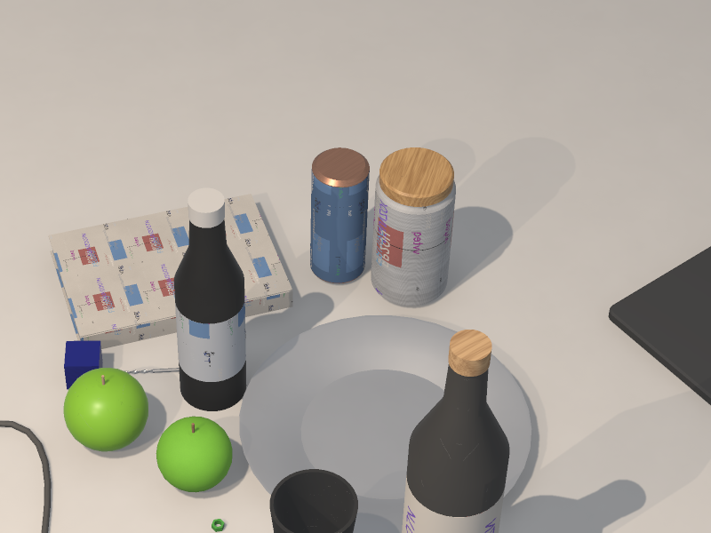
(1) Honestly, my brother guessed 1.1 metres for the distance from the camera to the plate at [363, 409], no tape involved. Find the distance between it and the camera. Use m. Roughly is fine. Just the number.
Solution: 1.6
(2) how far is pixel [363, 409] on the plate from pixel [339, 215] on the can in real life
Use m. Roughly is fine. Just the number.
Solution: 0.2
